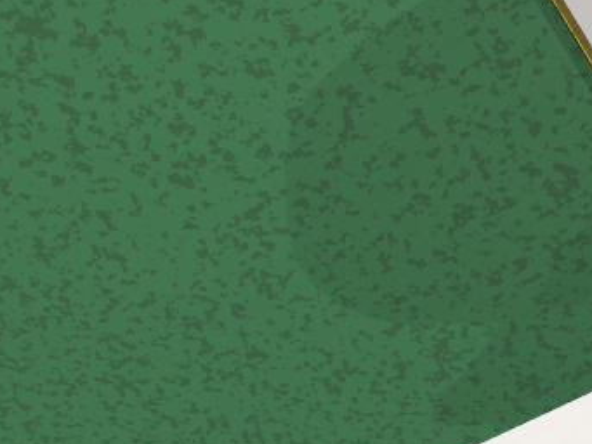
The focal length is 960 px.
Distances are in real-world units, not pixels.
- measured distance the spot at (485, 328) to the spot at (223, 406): 3 centimeters.
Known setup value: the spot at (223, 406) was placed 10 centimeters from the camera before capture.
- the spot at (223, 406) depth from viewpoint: 10 centimeters.
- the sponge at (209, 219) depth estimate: 9 centimeters.
